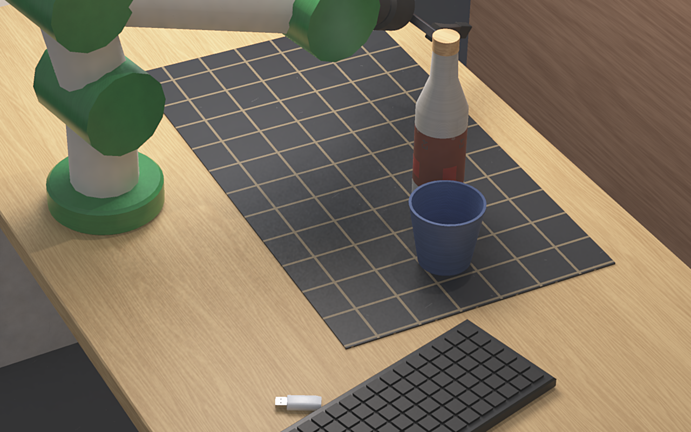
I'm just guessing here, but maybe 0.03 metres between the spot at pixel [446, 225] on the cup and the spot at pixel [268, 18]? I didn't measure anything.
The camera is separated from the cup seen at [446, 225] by 2.12 metres.
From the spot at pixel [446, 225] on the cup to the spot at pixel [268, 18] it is 0.3 metres.
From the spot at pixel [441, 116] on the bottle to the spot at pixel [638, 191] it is 0.71 metres.
